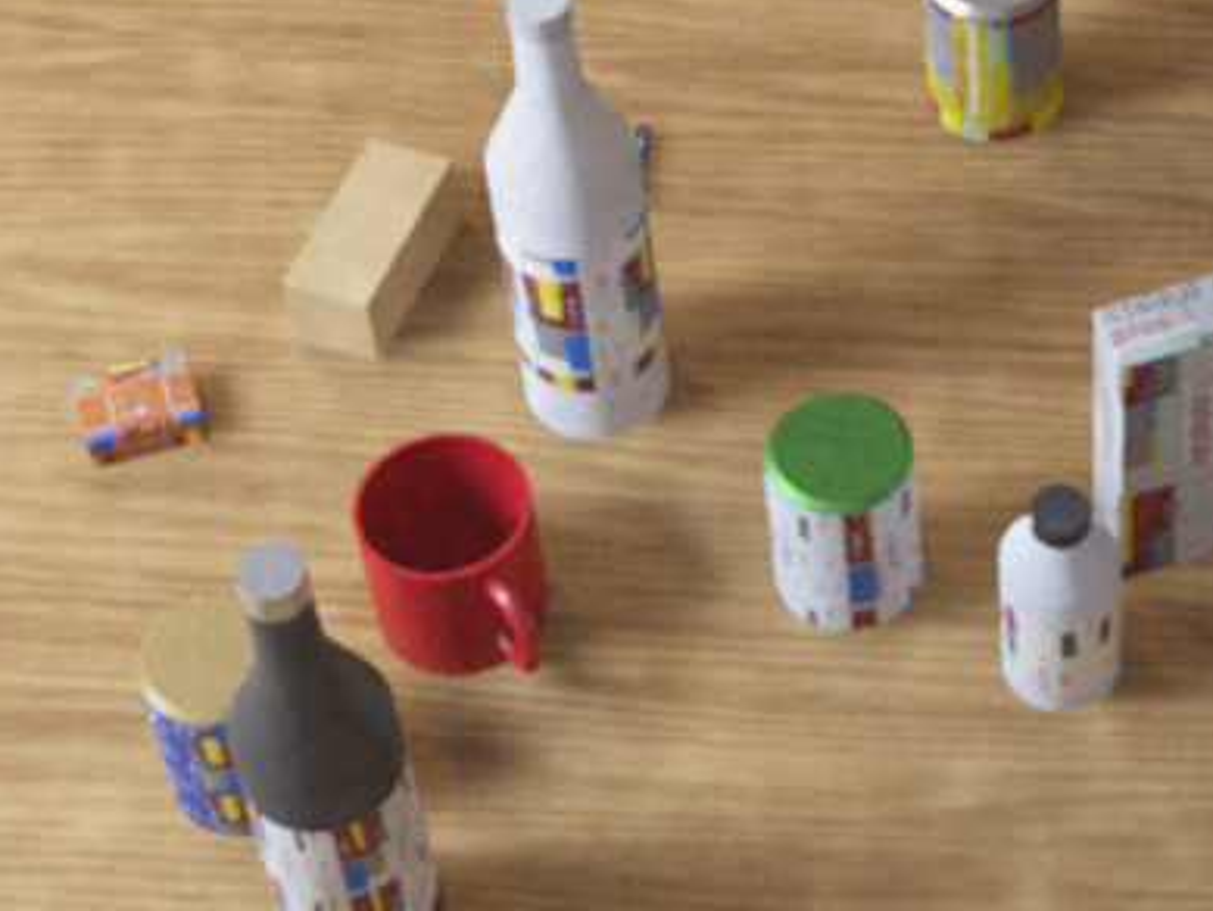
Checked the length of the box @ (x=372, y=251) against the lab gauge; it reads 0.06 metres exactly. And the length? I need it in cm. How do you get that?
Real span = 6.0 cm (your figure)
No estimate is needed, so the answer is 6.0 cm.
